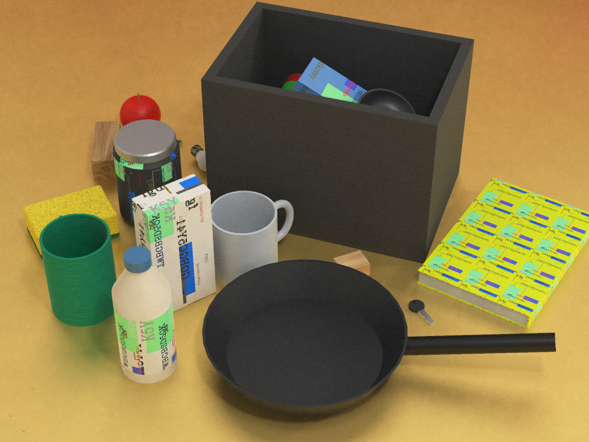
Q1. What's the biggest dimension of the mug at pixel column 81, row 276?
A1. ~0.14 meters

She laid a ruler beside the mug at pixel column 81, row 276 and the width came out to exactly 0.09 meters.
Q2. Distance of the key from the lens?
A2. ~1.61 meters

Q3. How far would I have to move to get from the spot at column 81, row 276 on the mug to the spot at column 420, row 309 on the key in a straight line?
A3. ~0.46 meters

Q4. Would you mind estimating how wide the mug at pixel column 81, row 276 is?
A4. 0.09 meters

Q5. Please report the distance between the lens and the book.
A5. ~1.67 meters

